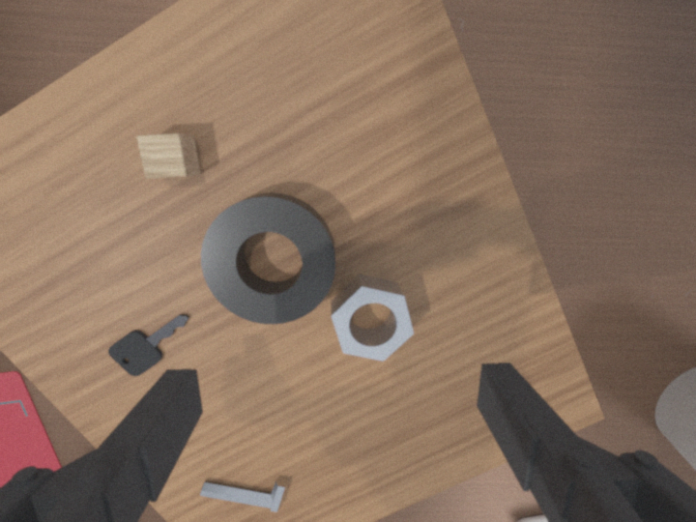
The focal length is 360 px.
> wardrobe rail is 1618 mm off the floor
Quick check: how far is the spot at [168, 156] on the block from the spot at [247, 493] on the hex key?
211 mm
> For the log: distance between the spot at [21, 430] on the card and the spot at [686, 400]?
It comes to 402 mm.
